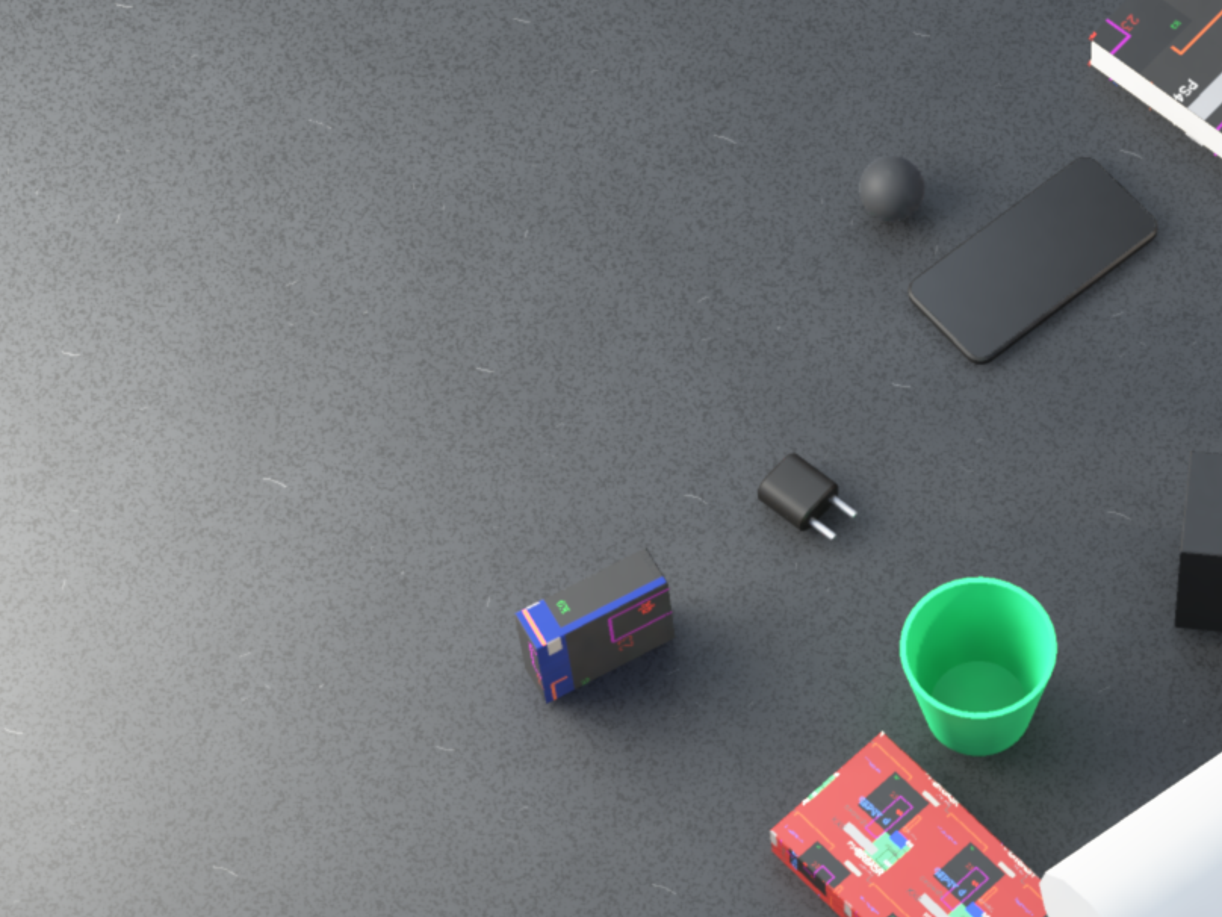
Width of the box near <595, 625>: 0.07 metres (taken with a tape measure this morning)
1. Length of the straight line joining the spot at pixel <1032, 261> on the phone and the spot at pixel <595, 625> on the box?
0.29 metres.
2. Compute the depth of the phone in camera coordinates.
2.18 metres.
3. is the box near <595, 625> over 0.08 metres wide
No.
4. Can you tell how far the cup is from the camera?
2.09 metres.
